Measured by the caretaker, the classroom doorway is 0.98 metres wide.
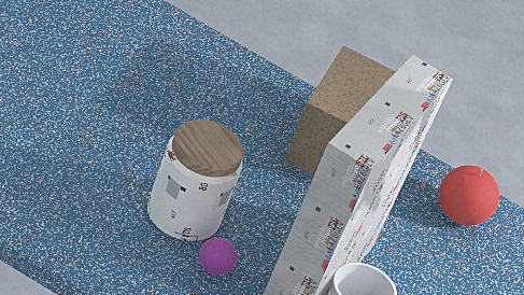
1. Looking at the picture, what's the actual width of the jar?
0.08 metres
